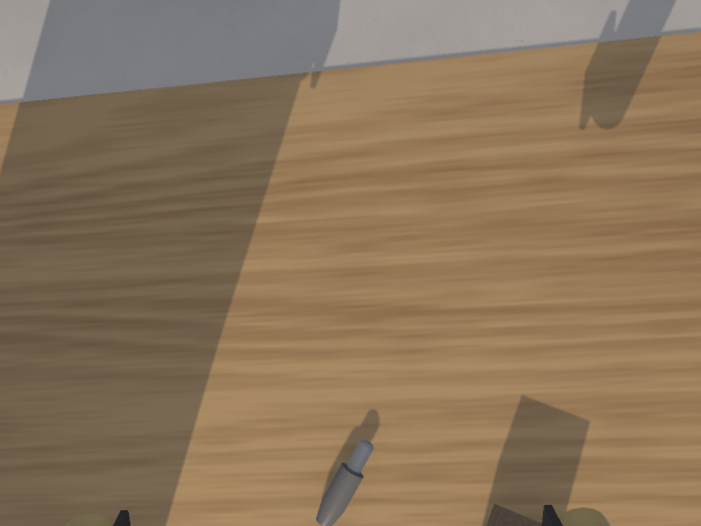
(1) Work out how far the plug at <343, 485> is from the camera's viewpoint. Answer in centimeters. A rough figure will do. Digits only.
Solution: 20
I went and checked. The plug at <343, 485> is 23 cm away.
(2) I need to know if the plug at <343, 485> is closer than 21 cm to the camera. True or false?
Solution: False.
